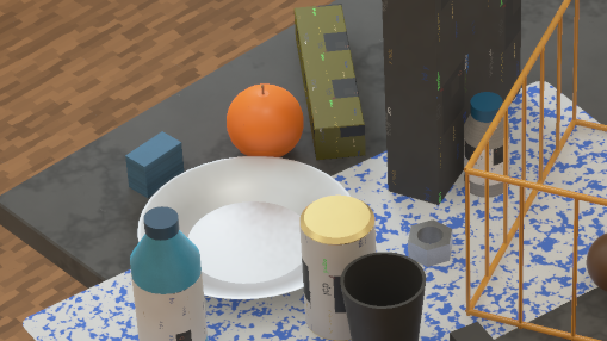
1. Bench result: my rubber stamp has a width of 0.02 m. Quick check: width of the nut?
Roughly 0.04 m.
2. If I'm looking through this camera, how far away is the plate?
Roughly 2.62 m.
